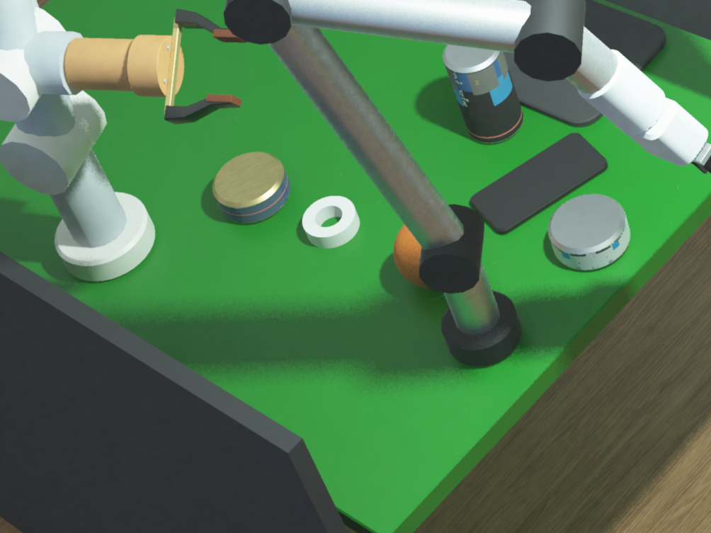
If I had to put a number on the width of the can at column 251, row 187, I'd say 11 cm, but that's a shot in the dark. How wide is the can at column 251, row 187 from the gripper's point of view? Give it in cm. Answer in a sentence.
In reality, the can at column 251, row 187 is 8 cm wide.
